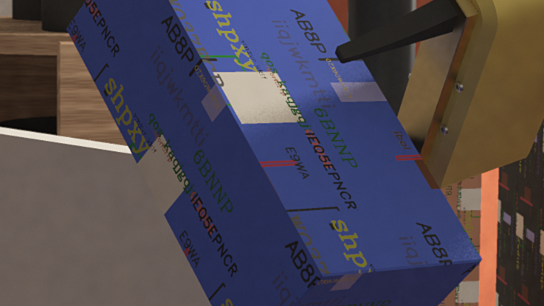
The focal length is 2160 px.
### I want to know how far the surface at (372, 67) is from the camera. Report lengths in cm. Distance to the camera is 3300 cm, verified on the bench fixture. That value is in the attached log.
Roughly 127.8 cm. The 3300 cm figure must have the wrong number or unit.

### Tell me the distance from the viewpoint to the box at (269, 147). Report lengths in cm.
About 87.7 cm

